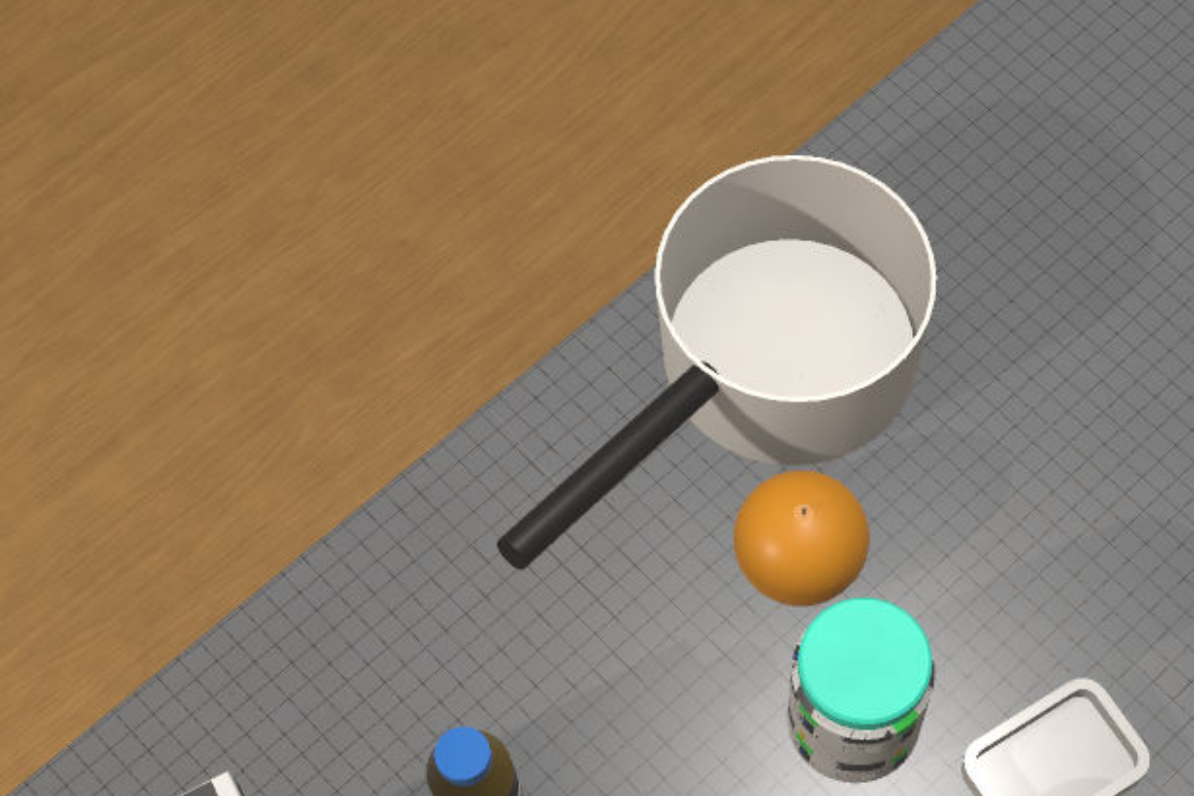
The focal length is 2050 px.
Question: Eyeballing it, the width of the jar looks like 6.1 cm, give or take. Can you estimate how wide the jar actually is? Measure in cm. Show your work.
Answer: Depth ≈ 112.7 cm
Edge pixels: (792, 683), (929, 696)
Span in the image = √((929 − 792)² + (696 − 683)²) = 138 px
Actual span = depth × span in the image ÷ focal length = 112.7 × 138 ÷ 2050 = 7.6 cm
